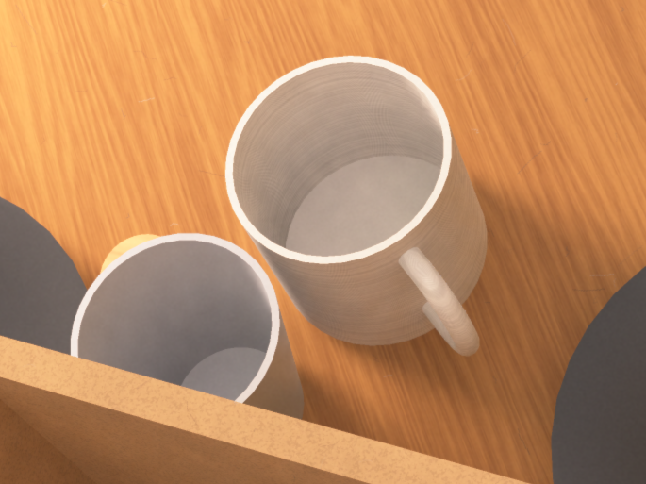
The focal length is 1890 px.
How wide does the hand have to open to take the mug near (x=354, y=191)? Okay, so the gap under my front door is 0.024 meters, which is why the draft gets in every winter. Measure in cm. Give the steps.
Distance: about 74.9 cm
Edge pixels: (263, 257), (468, 179)
Size in the image = sqrt((468 - 263)^2 + (257 - 179)^2) = 219 px
Actual size = distance * size in the image / focal length = 74.9 * 219 / 1890 = 8.7 cm
